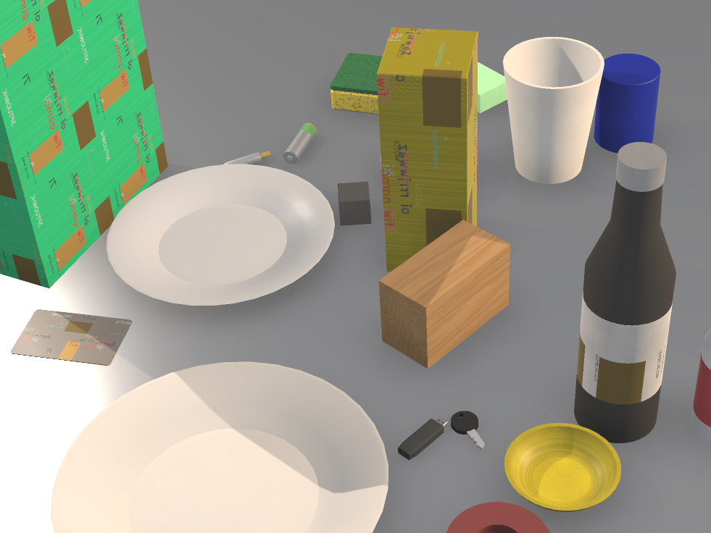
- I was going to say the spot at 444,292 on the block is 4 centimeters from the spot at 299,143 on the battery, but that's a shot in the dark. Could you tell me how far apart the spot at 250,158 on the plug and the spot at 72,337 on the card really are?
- approx 26.6 centimeters
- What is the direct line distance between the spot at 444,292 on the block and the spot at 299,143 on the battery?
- approx 31.1 centimeters
